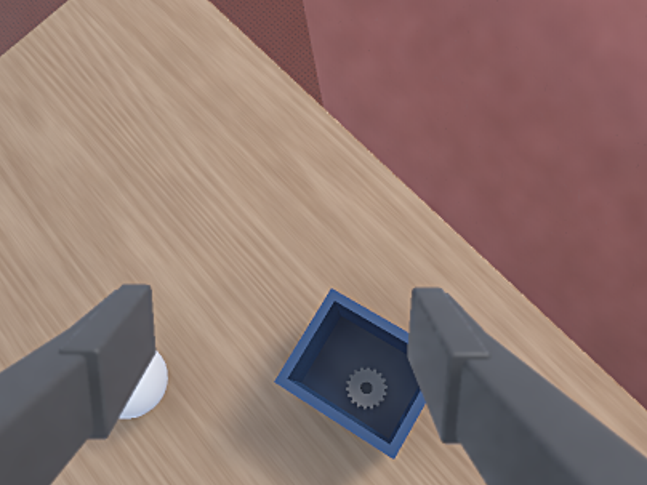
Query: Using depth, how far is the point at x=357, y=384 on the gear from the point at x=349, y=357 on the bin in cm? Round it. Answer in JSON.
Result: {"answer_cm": 3}
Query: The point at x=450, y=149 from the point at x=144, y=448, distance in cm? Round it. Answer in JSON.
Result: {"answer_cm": 66}
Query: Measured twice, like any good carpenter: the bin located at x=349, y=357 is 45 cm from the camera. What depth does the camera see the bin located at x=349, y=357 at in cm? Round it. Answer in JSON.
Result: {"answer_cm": 45}
